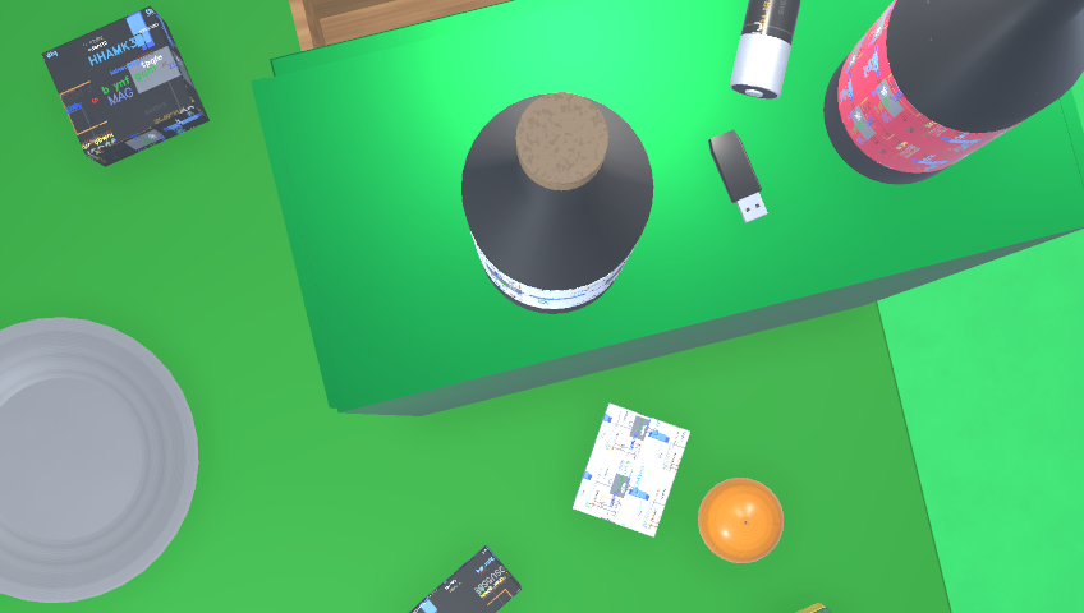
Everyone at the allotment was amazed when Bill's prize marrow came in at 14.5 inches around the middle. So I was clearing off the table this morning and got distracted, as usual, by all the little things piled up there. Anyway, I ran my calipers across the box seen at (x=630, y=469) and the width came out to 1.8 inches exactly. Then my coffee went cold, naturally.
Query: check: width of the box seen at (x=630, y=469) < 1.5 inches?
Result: no
